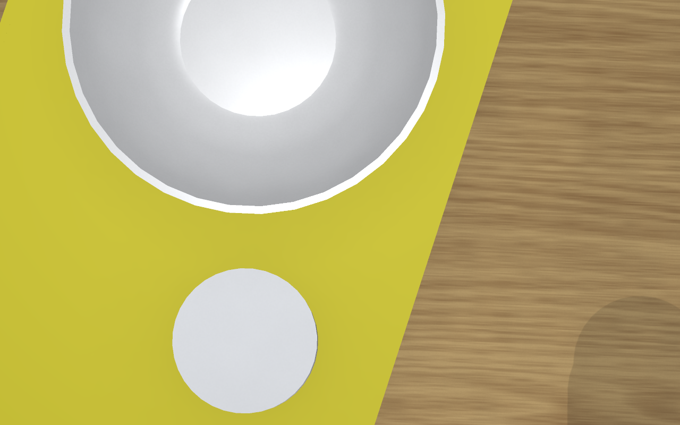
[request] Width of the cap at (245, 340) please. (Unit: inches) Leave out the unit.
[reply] 2.3
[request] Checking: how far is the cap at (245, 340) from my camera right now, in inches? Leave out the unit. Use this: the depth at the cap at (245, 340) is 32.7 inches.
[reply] 32.7
